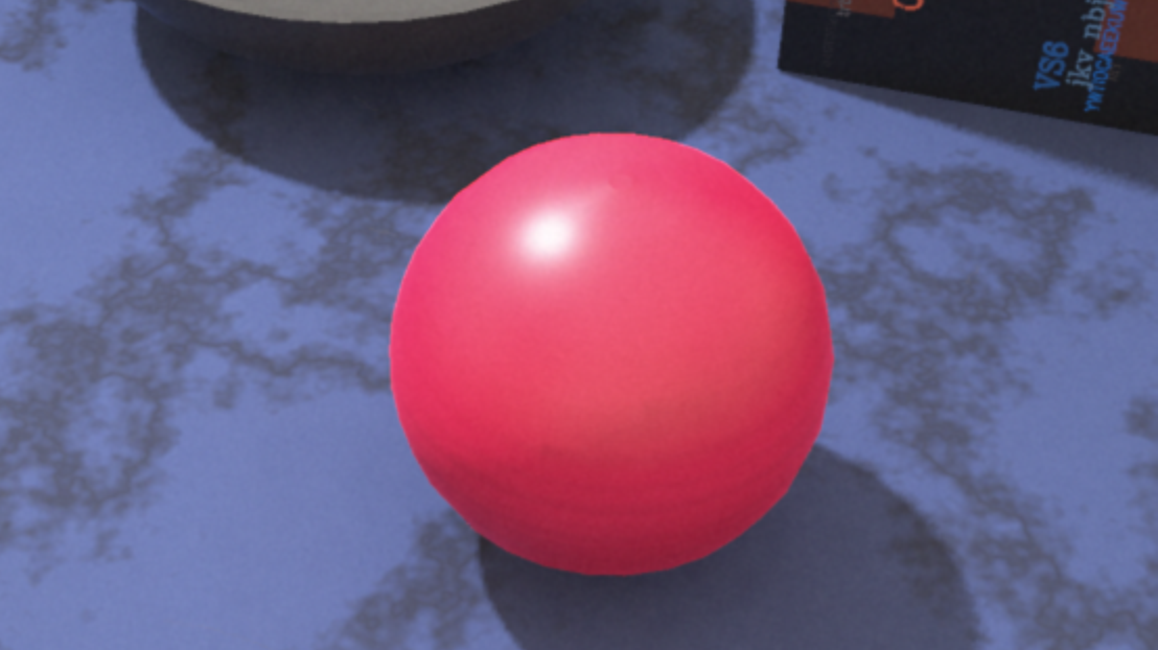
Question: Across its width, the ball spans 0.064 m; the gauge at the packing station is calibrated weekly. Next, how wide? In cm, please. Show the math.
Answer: Physical span = 6.4 cm (from the question)
Answer: 6.4 cm
